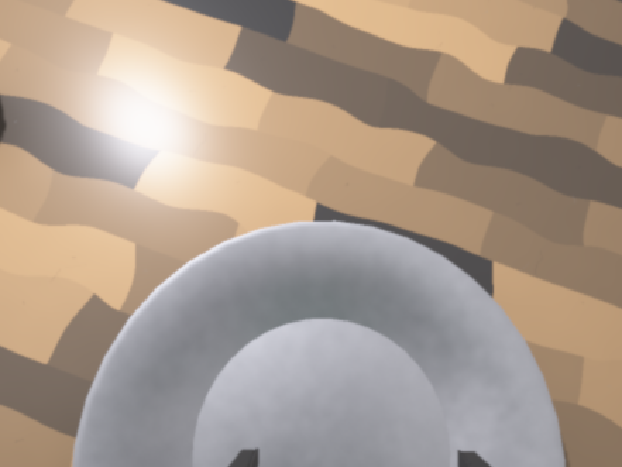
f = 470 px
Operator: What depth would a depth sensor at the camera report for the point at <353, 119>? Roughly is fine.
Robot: 25 centimeters.
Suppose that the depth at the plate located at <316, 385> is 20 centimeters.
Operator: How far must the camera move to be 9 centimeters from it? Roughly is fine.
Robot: 11 centimeters.
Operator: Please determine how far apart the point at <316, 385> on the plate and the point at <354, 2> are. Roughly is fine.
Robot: 21 centimeters.
